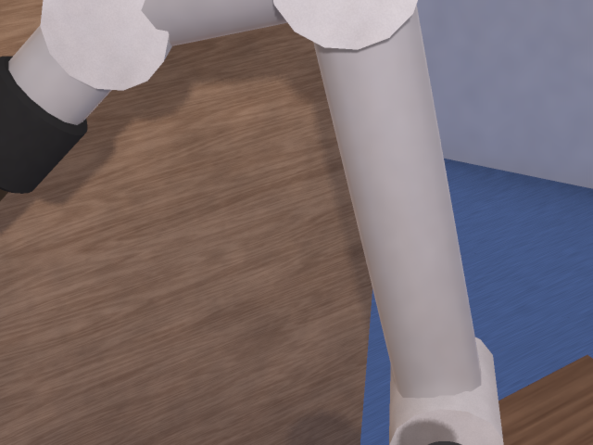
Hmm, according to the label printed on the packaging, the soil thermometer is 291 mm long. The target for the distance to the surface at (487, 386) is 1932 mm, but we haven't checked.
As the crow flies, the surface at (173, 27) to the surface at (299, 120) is 442 mm.
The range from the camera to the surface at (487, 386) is 586 mm.
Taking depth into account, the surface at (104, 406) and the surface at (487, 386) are 505 mm apart.
